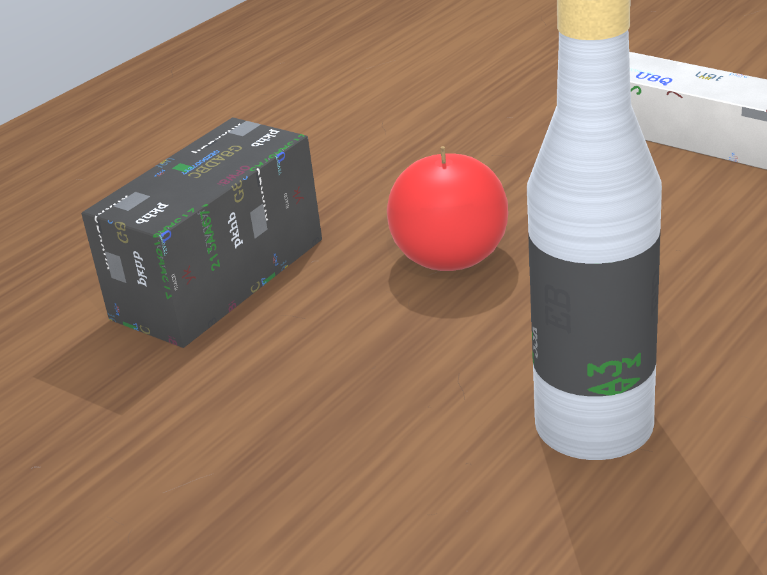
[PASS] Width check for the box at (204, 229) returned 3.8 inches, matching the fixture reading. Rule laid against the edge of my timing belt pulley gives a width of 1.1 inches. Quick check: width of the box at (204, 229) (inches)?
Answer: 3.8 inches
